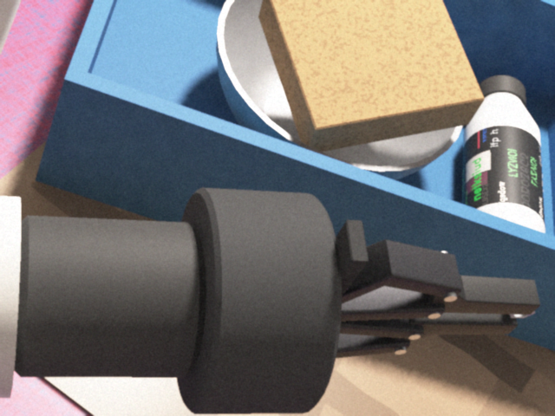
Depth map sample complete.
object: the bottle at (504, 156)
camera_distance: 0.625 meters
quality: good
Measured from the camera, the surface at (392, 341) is 0.447 meters away.
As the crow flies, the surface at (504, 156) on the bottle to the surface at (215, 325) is 0.313 meters.
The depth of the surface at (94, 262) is 0.368 meters.
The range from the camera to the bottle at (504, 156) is 0.625 meters.
